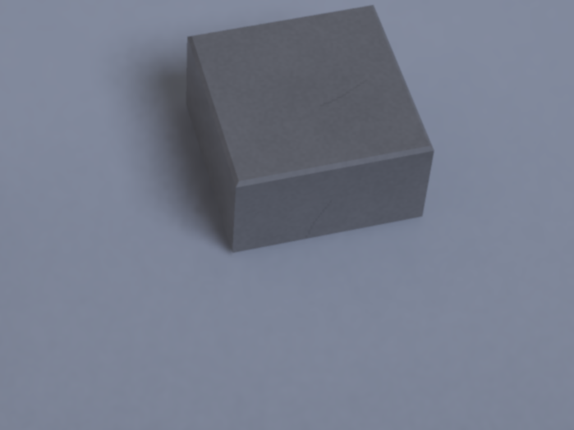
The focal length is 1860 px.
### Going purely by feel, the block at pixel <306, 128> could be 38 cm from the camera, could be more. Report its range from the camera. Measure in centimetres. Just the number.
30.6

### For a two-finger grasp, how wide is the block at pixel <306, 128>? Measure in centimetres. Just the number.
3.8

